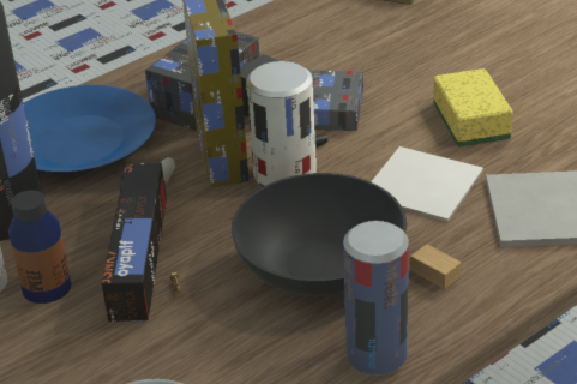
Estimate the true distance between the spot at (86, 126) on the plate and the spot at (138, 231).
26.8 centimetres
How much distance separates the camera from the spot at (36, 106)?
144.6 centimetres
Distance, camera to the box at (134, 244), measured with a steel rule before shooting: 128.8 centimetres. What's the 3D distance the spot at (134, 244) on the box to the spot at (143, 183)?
10.5 centimetres
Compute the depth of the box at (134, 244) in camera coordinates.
128.8 centimetres
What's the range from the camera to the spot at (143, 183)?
137.3 centimetres
